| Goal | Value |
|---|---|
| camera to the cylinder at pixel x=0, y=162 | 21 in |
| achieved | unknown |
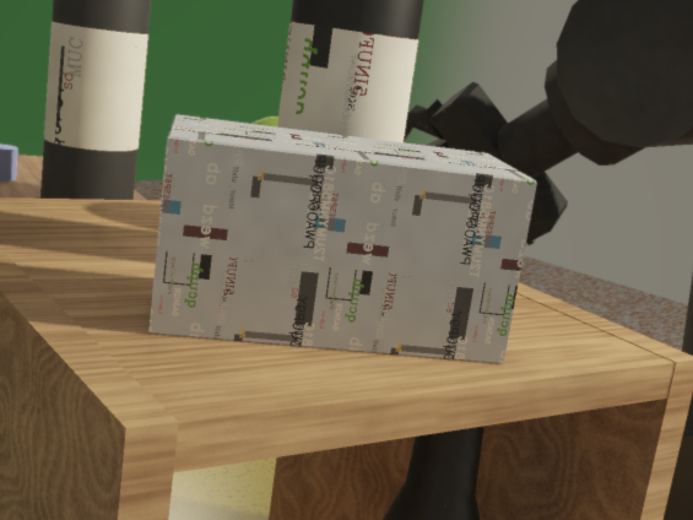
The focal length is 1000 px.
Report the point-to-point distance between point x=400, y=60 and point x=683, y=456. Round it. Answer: roughly 14 in
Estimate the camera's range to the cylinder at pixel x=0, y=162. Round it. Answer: roughly 27 in
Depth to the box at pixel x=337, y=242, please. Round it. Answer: roughly 14 in
